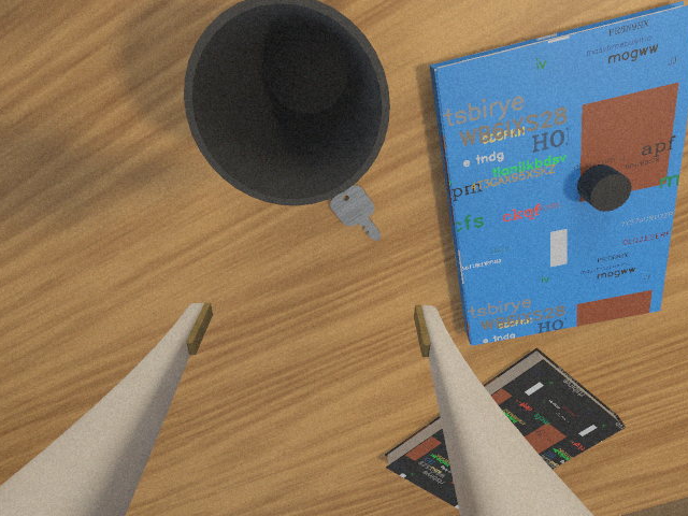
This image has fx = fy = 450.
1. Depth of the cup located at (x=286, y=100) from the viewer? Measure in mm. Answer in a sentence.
The z-distance from the camera to the cup located at (x=286, y=100) is 264 mm.
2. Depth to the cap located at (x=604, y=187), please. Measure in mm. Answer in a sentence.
Seen from the camera, the cap located at (x=604, y=187) lies at a depth of 260 mm.
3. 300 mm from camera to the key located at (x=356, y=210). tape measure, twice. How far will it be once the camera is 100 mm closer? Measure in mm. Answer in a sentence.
That would be 200 mm.
